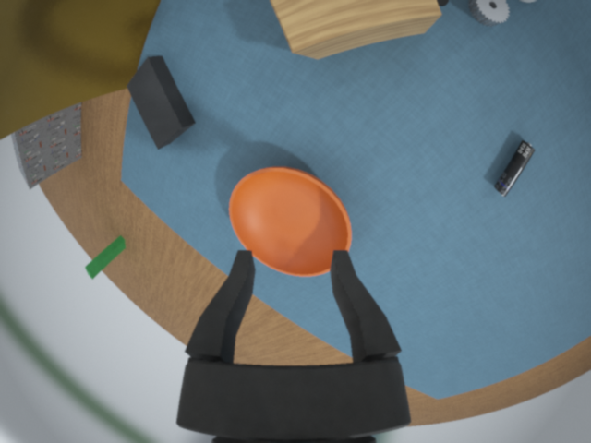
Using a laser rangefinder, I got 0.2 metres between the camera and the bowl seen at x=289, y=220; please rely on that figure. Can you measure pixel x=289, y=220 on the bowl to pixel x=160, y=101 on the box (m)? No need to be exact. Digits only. 0.15
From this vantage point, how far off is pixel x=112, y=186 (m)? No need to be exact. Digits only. 1.24
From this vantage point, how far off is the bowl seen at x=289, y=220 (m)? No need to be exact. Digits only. 0.2
